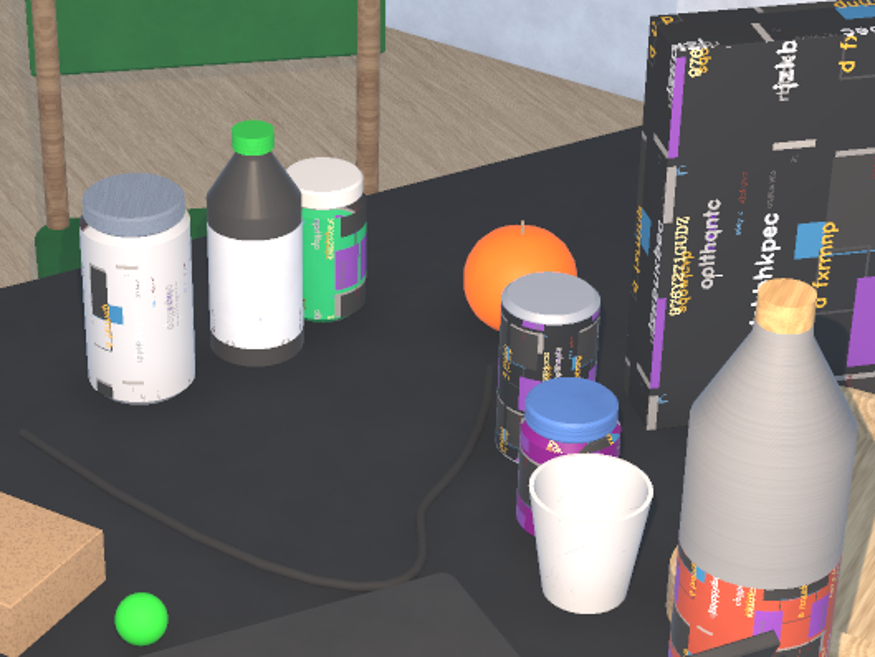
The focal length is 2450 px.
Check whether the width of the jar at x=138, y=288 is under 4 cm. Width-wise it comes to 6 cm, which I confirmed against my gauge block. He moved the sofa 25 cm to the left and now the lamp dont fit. no
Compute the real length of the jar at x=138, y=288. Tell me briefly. 13 cm end to end.
